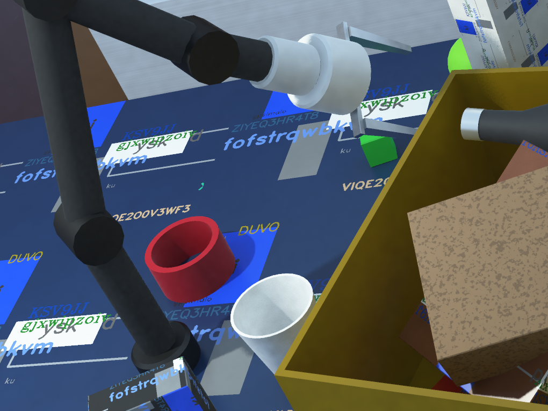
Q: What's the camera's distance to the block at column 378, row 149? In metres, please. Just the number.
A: 1.47
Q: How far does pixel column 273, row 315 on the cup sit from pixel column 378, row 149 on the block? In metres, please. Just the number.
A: 0.28
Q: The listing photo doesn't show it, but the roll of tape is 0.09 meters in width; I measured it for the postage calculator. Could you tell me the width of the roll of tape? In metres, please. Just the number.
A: 0.09
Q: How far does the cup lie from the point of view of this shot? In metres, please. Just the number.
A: 1.3
